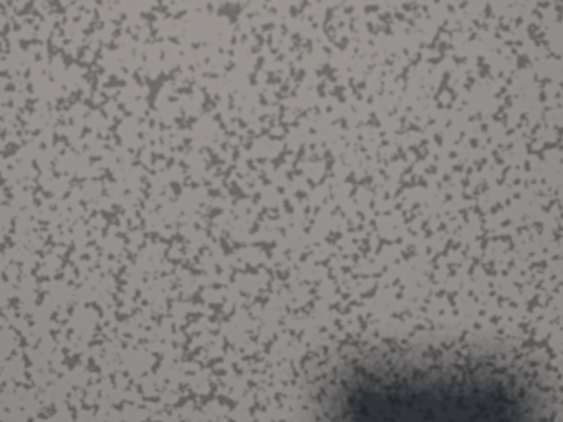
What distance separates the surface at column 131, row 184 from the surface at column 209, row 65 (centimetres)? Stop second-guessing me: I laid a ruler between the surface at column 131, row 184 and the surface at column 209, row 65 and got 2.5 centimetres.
2.5 centimetres.
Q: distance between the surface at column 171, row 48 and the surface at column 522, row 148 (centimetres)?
Approx. 6.4 centimetres.
